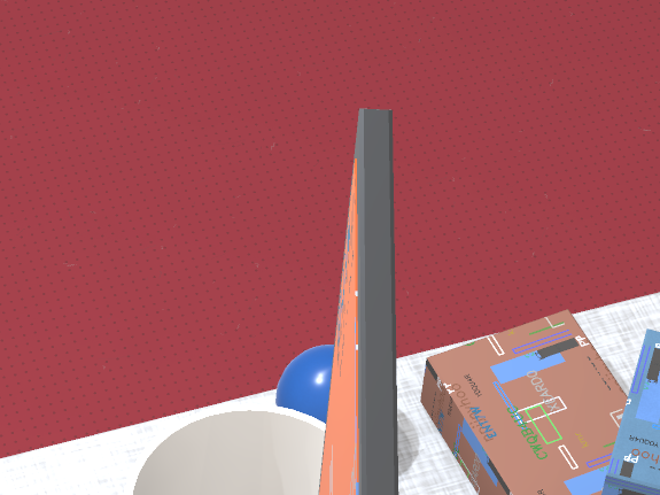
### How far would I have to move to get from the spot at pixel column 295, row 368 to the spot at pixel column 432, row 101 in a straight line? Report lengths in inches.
approximately 49 in

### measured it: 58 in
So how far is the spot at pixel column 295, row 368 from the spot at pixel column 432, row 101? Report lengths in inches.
58 in

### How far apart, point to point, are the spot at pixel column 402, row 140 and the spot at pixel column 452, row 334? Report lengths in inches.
approximately 9.3 in

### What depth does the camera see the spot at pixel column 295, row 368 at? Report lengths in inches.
approximately 51.9 in

